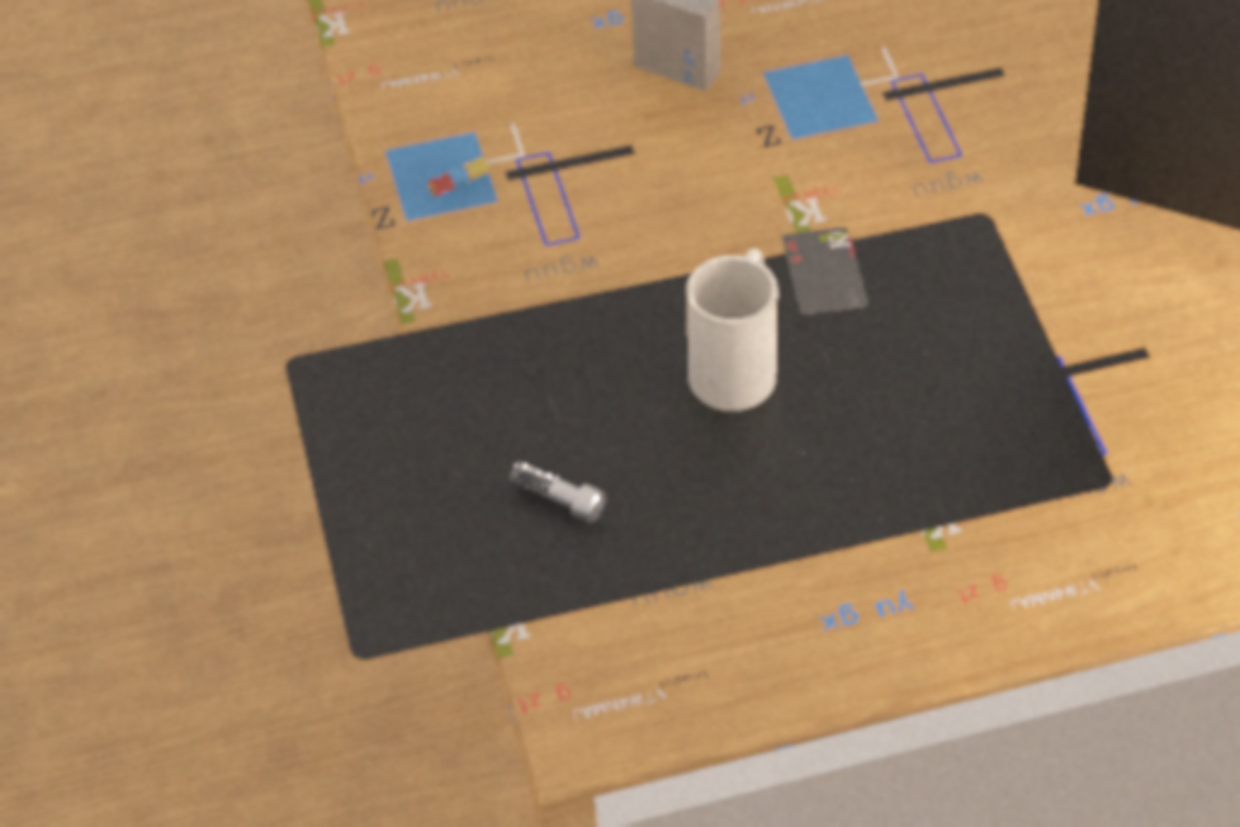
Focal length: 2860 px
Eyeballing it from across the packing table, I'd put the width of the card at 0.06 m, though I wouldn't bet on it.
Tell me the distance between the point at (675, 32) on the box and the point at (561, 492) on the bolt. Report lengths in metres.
Around 0.46 m.

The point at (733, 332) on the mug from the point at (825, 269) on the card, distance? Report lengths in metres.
I'd say 0.18 m.

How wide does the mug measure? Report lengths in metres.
Around 0.06 m, I'd say.

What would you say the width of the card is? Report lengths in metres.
Probably around 0.05 m.

